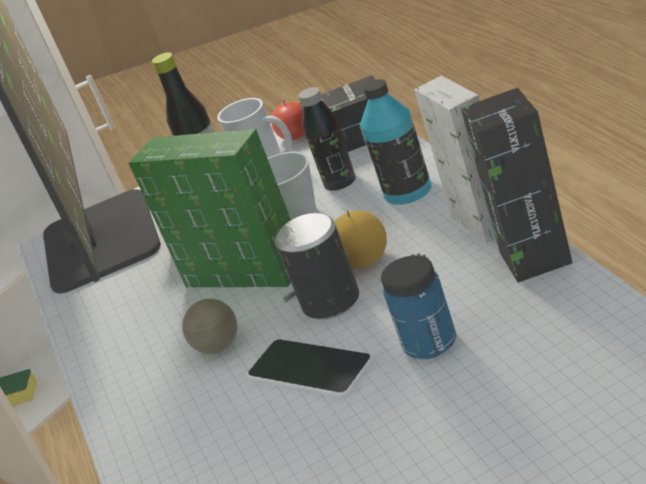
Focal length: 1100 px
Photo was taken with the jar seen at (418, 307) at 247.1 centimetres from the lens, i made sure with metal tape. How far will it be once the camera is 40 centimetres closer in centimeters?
Going by the figure you gave, it's 207.1 centimetres.
